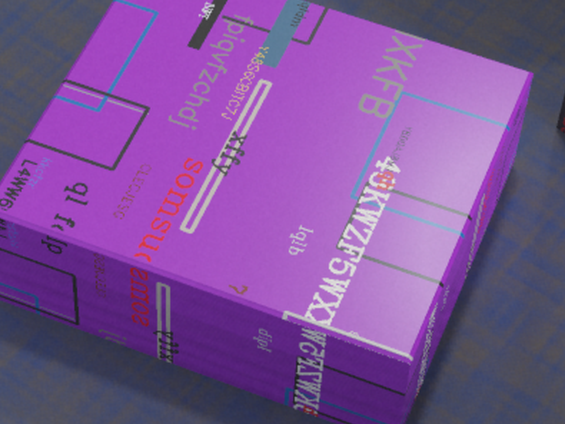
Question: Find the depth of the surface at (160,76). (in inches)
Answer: 14.9 in or so.

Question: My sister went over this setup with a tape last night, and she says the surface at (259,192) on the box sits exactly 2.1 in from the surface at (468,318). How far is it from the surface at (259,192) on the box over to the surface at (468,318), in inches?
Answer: I get 2.1 in.

